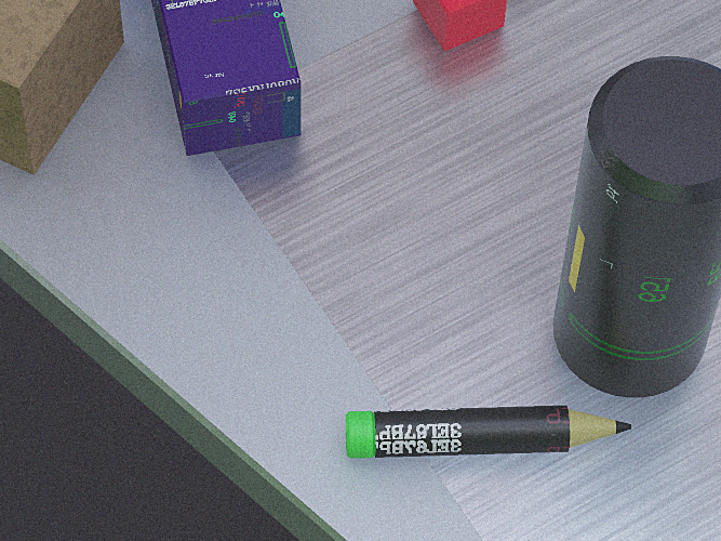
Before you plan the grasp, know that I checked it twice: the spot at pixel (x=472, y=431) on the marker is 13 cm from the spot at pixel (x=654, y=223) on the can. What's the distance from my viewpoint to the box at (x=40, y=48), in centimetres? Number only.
98.8
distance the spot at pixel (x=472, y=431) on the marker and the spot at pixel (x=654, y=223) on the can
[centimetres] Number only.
13
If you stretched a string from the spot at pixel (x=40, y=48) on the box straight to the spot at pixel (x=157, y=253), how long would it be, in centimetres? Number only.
9.4
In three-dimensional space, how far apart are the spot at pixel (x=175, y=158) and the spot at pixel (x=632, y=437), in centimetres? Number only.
21.8
